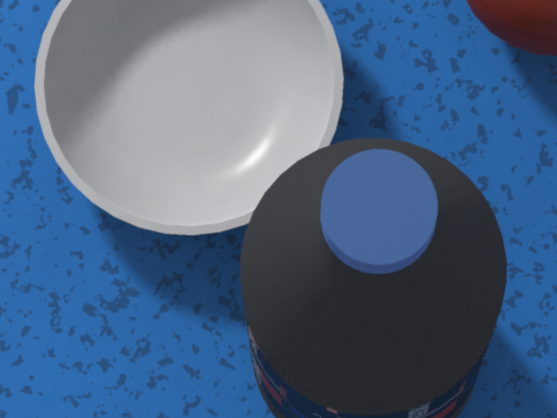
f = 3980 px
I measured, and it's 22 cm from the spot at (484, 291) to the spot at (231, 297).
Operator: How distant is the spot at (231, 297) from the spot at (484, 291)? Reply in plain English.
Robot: I get 22 cm.
